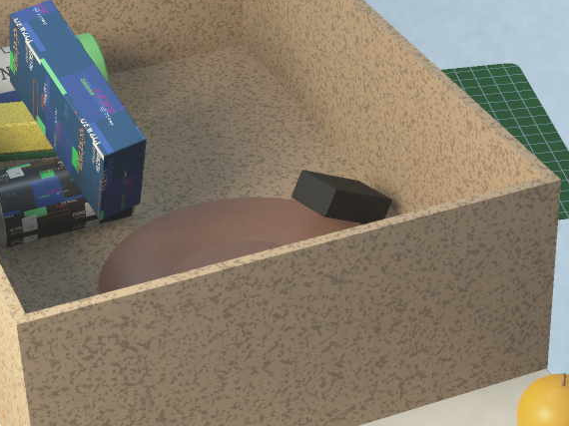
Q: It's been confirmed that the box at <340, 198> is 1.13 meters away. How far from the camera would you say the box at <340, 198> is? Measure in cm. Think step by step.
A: Distance from the camera = 113.0 cm (as stated)
No estimate is needed, so the answer is 113.0 cm.
